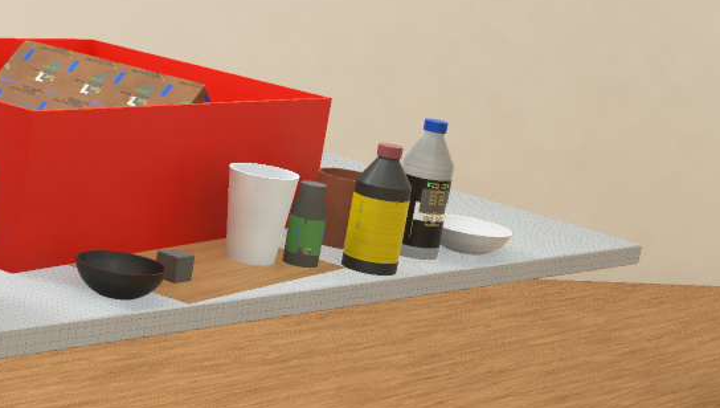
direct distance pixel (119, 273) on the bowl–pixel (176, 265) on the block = 14 cm
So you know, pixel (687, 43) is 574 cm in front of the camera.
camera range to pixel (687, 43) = 574 cm
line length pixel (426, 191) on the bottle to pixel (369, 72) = 298 cm
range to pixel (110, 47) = 243 cm
